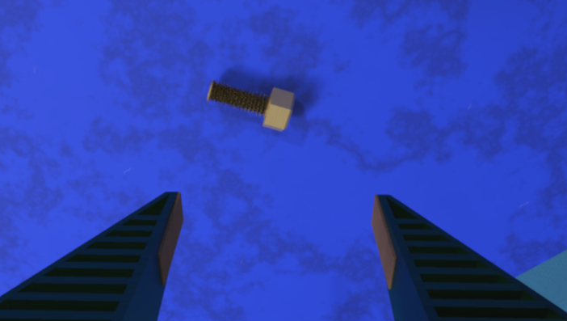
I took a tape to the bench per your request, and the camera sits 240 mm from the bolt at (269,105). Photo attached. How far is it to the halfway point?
120 mm.
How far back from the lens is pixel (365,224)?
286 mm.
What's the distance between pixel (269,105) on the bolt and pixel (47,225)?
155 mm.
